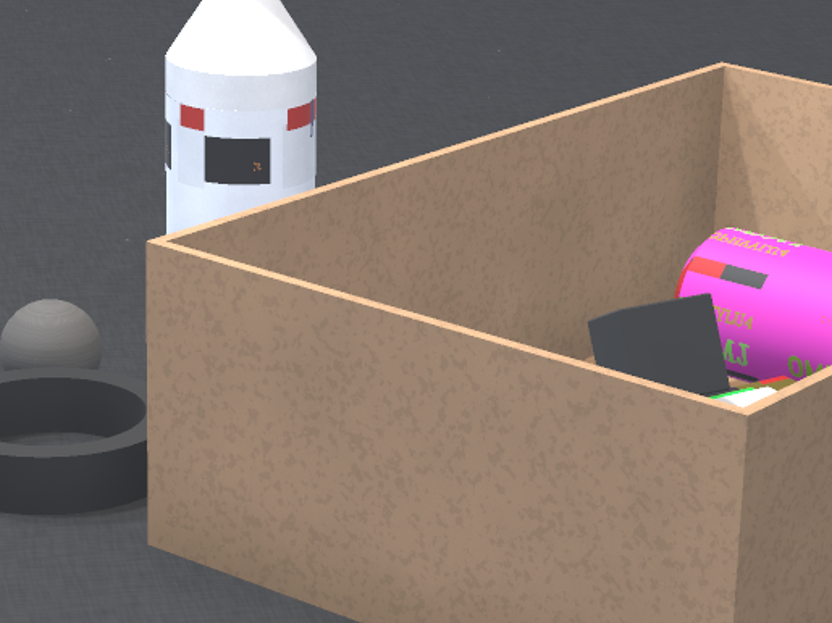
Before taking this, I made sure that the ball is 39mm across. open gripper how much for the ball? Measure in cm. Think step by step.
Real span = 3.9 cm, as given
No estimate is needed, so the answer is 3.9 cm.
